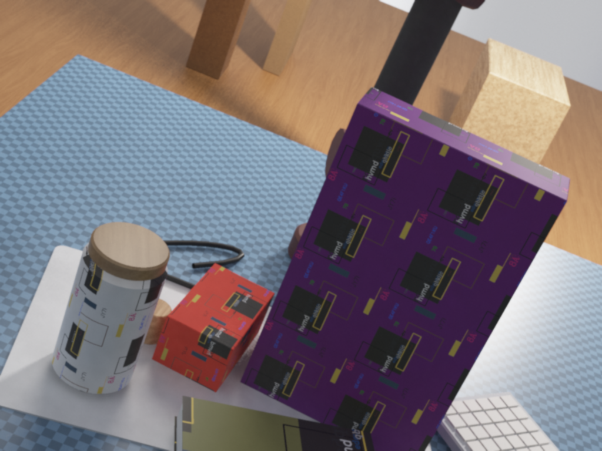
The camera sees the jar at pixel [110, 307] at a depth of 33 inches.
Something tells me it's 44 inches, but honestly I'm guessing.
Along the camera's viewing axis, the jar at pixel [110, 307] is 33 inches out.
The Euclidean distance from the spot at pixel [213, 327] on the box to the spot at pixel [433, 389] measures 9 inches.
